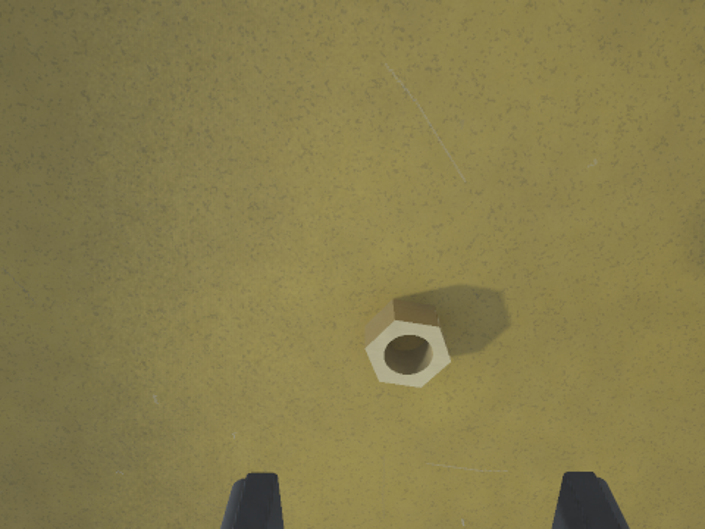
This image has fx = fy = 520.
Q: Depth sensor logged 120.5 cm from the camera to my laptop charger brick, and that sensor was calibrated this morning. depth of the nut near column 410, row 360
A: 18.4 cm.
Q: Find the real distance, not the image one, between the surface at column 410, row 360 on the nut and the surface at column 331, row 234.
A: 5.4 cm.
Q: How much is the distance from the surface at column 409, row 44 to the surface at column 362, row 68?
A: 1.4 cm.
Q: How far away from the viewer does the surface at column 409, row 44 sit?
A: 14.3 cm.
